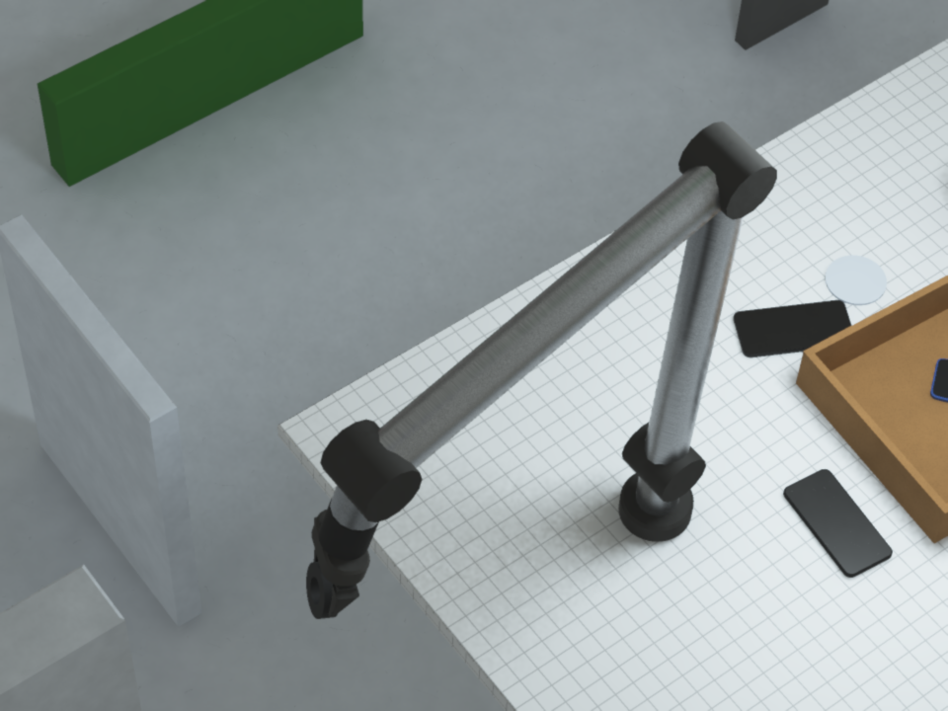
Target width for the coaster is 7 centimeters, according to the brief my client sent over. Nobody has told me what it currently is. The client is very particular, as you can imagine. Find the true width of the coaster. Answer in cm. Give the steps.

Distance ≈ 337.5 cm
Endpoints: (826, 279), (886, 279)
Apparent span = 886 - 826 = 60 px
Focal length ≈ 2400 px
True span = distance * apparent span / focal length = 337.5 * 60 / 2400 = 8.4 cm
